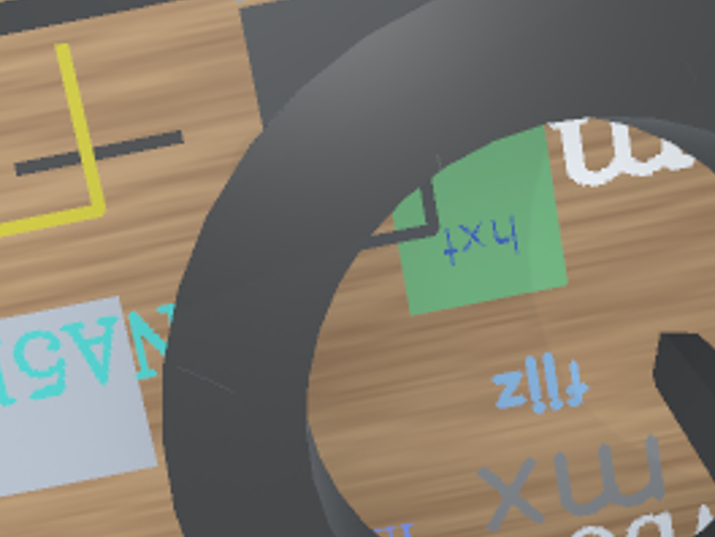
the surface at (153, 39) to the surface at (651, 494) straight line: 10.4 cm
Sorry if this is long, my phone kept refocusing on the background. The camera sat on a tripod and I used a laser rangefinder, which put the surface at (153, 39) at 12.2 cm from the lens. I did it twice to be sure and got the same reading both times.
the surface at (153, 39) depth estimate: 12.2 cm
